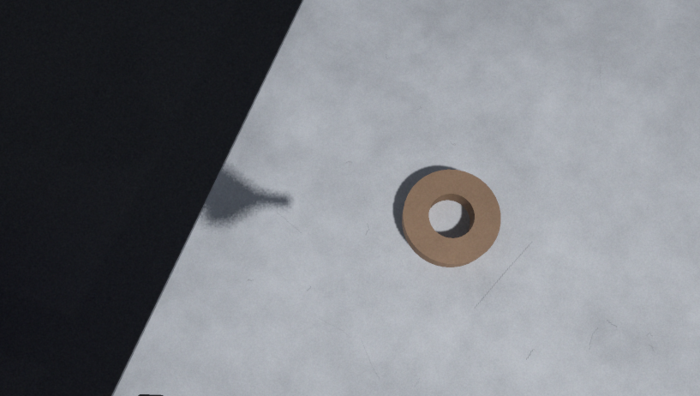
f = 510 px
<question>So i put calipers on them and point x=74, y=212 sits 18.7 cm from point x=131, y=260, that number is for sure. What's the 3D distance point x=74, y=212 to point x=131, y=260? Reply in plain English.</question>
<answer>From point x=74, y=212 to point x=131, y=260 it is 18.7 cm.</answer>
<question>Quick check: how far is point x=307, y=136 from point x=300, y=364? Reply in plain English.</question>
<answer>The Euclidean distance from point x=307, y=136 to point x=300, y=364 measures 14.6 cm.</answer>
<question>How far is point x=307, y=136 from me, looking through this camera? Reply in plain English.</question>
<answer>The camera is separated from point x=307, y=136 by 34.4 cm.</answer>
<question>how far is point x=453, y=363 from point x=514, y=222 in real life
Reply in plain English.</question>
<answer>From point x=514, y=222 to point x=453, y=363 it is 9.4 cm.</answer>
